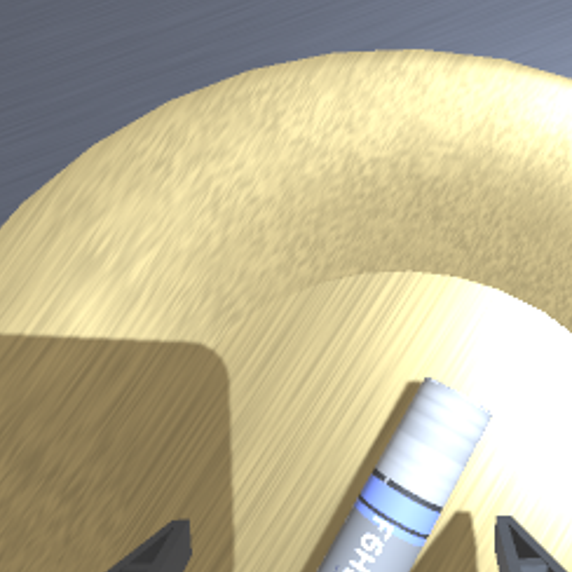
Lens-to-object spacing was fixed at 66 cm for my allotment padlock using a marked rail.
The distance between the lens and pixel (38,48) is 16 cm.
